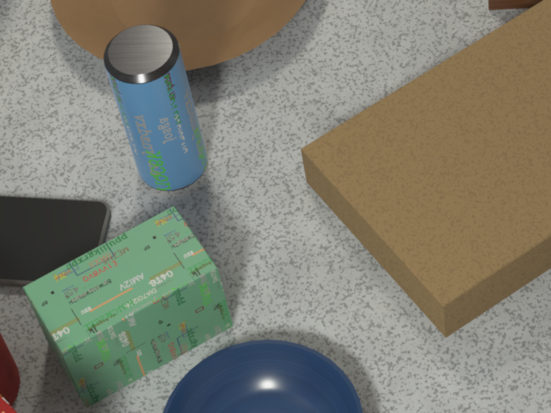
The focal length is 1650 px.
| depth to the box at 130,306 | 108.2 cm. |
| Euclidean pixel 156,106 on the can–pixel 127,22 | 20.3 cm. |
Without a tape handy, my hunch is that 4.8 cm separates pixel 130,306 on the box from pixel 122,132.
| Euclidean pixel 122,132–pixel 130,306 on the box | 22.2 cm. |
